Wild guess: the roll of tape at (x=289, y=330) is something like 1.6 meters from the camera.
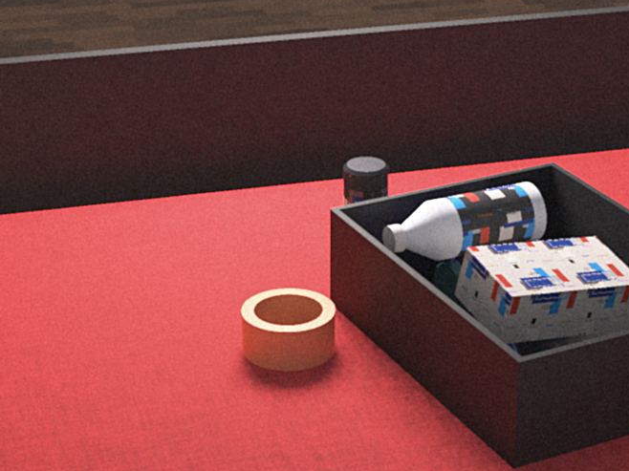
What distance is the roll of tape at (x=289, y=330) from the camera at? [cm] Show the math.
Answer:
Real size ≈ 10.0 cm
Opposite edges: (242, 329), (335, 329)
Apparent size = 335 − 242 = 93 px
Focal length ≈ 1720 px
Distance from the camera = focal length × real size ÷ apparent size = 1720 × 10.0 ÷ 93 = 184.9 cm
